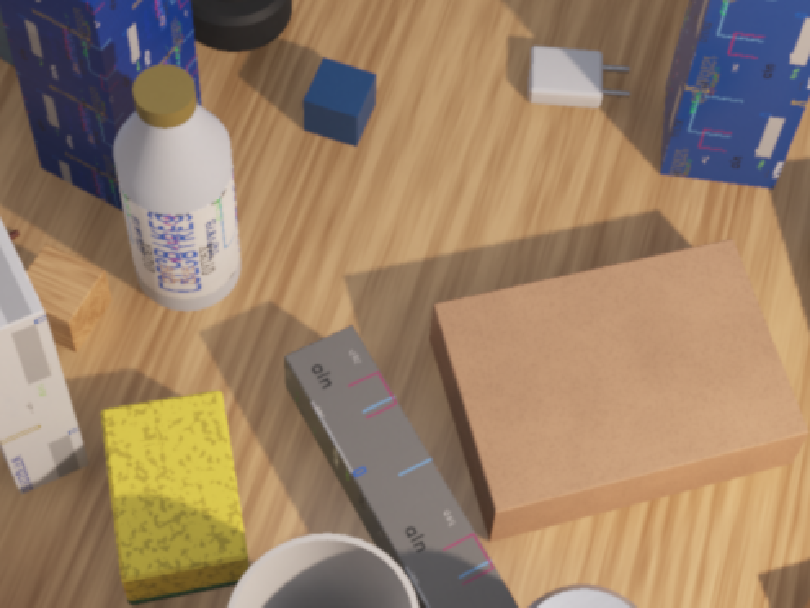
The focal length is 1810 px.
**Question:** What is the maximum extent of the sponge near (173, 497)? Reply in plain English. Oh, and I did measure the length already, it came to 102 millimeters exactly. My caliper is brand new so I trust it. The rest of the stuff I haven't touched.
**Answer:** The longest visible dimension of the sponge near (173, 497) is 102 millimeters.

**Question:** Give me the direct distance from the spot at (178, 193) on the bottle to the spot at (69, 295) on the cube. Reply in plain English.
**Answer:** A string stretched from the spot at (178, 193) on the bottle to the spot at (69, 295) on the cube would measure 111 millimeters.

